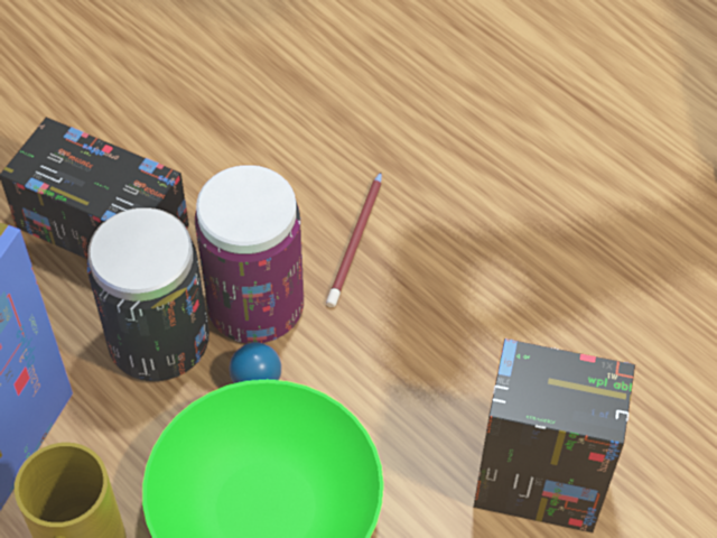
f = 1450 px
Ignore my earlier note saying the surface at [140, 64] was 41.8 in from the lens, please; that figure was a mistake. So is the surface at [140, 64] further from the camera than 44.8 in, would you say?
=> Yes
